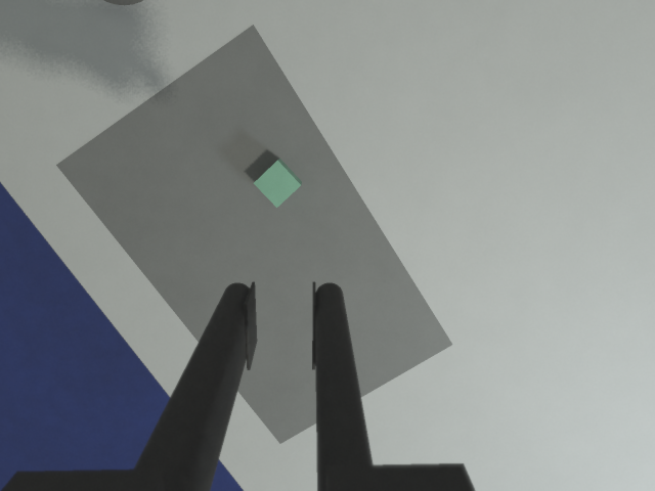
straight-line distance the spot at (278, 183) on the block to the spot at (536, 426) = 44.8 cm.
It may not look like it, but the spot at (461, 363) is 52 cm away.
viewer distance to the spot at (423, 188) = 46.5 cm.
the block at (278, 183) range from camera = 42.5 cm.
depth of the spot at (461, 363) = 52 cm.
